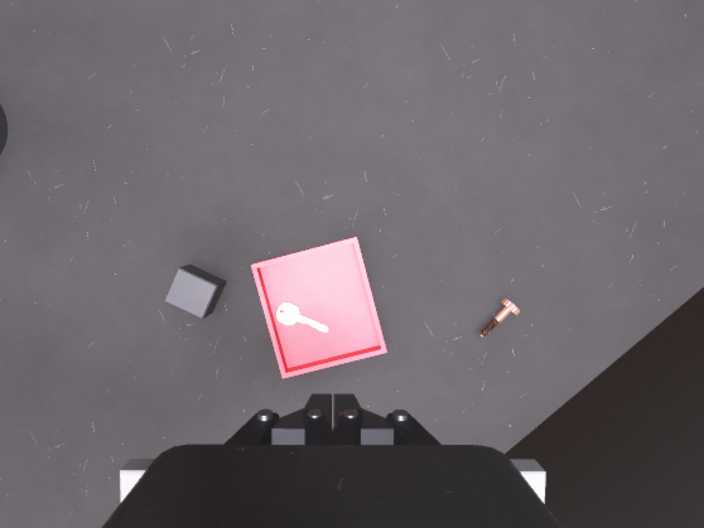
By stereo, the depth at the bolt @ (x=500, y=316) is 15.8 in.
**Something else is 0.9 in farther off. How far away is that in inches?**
16.7 in.

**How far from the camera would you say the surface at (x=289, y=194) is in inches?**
15.7 in.

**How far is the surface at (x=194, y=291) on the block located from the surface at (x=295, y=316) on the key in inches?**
4 in.

